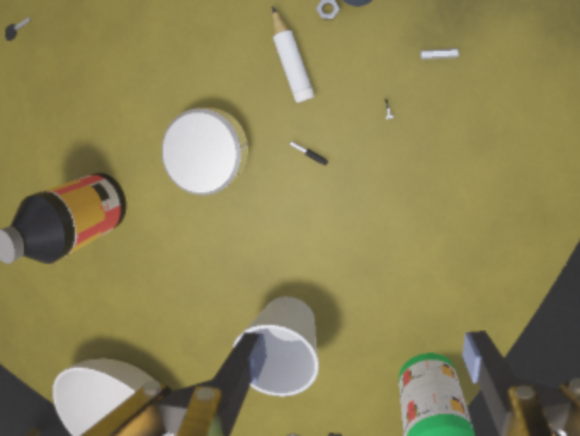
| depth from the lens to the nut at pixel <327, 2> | 0.36 metres |
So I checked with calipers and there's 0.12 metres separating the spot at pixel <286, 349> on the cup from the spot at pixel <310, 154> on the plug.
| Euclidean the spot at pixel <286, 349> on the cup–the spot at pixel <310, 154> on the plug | 0.12 metres |
